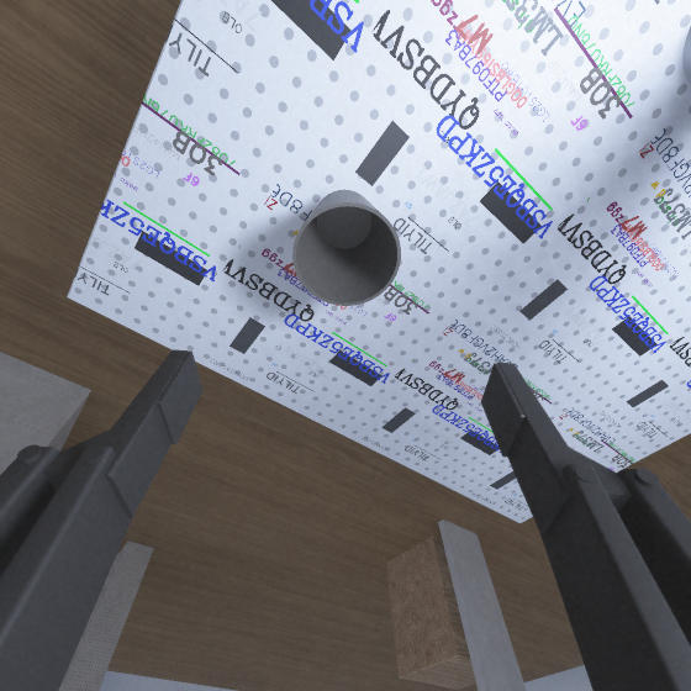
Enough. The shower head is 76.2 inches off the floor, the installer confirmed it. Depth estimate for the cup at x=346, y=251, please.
Around 16 inches.
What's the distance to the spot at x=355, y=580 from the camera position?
Around 91.4 inches.
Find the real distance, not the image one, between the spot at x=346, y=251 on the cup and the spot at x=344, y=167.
Around 3.3 inches.
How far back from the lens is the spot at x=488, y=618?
Around 64.5 inches.
